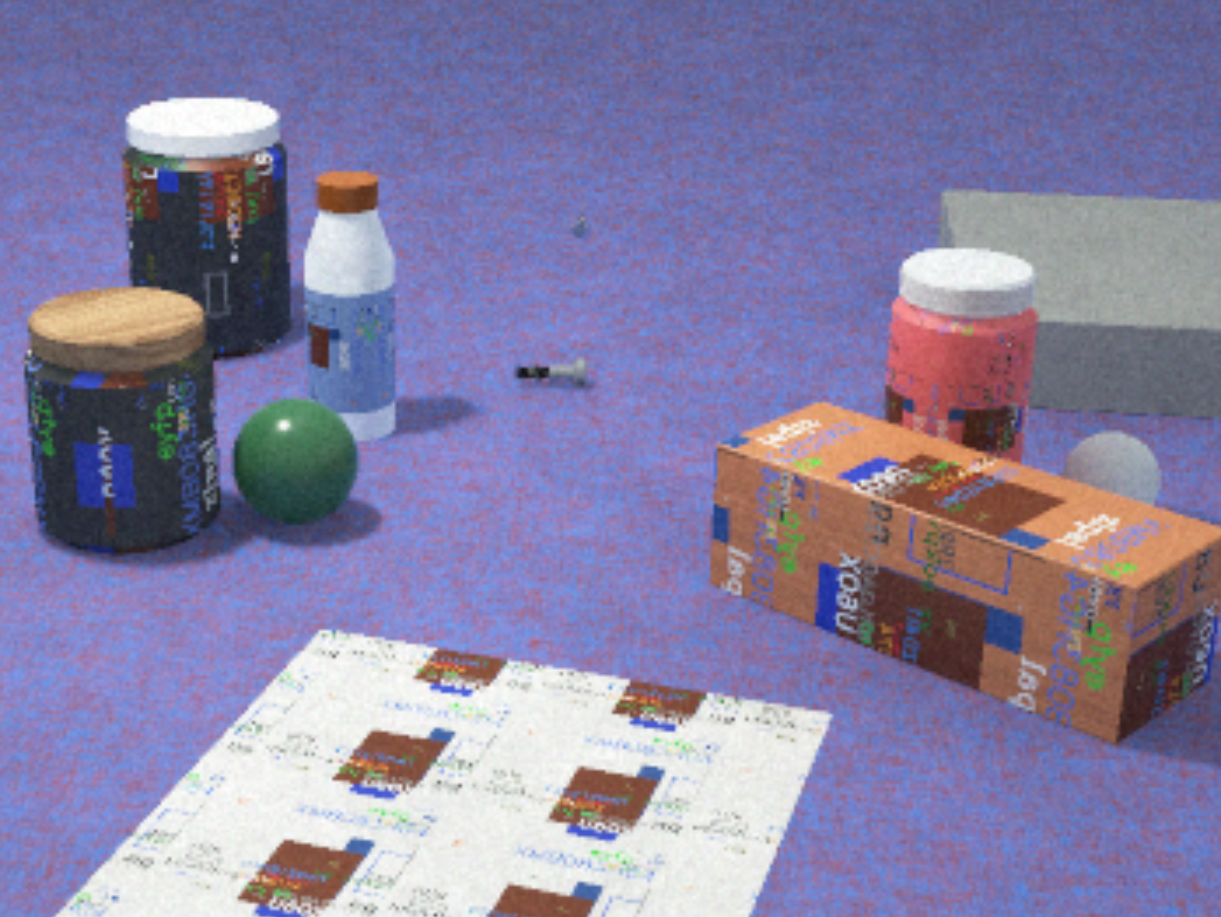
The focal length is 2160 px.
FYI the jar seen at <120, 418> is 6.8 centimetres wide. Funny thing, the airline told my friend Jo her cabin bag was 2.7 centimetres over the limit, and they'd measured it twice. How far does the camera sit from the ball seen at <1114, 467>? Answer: The camera sees the ball seen at <1114, 467> at a depth of 82.3 centimetres.
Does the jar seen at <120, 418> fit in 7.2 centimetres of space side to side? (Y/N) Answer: Y
